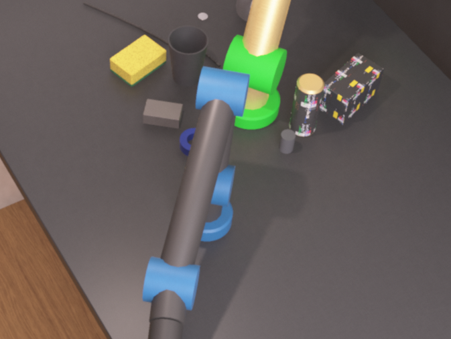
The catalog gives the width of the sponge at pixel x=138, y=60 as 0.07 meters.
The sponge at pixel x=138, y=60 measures 0.07 meters across.
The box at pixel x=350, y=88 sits 1.91 meters from the camera.
